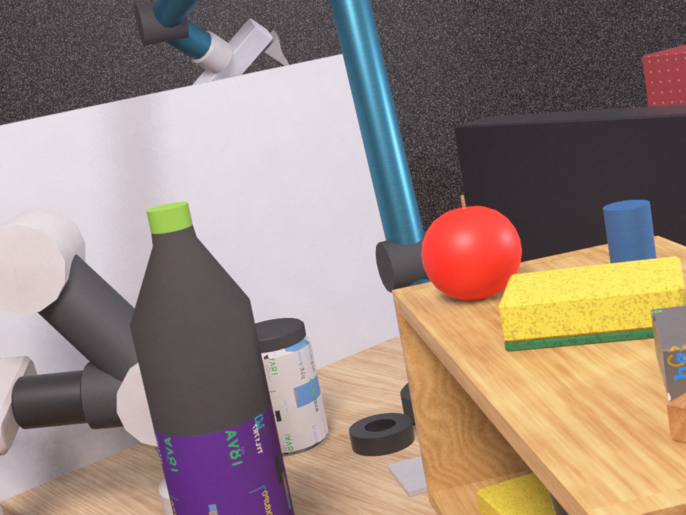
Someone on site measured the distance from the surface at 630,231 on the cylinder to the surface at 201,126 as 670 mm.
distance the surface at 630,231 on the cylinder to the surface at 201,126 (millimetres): 670
